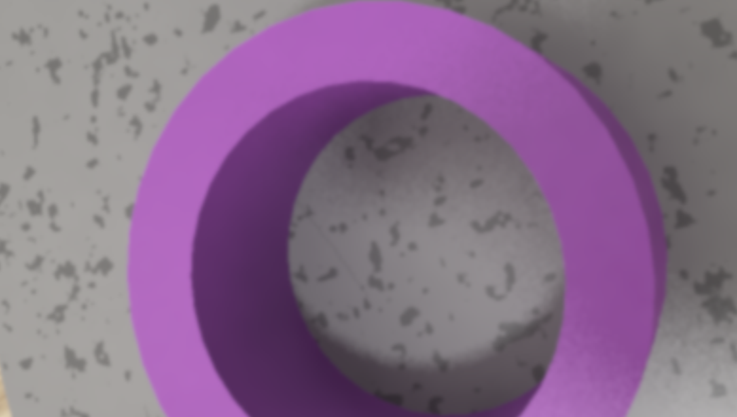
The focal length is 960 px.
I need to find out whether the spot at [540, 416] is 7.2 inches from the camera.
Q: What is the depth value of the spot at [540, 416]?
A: 6.9 inches.
